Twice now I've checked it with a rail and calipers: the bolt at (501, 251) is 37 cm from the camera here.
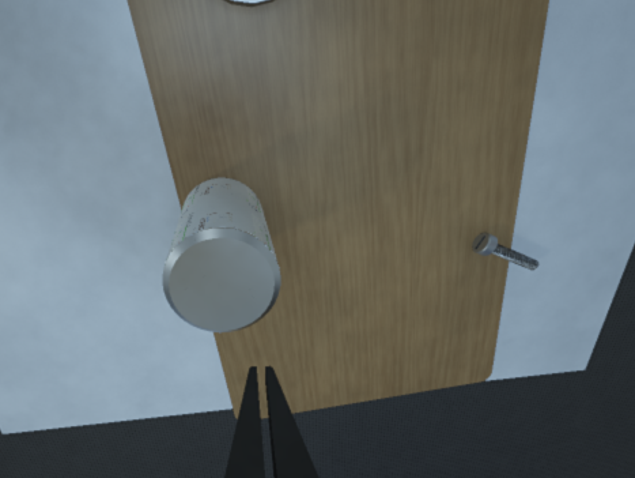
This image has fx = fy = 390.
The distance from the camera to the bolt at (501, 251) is 37 cm.
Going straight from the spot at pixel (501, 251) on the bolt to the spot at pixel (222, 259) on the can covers 26.4 cm.
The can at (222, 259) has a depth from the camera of 20.1 cm.
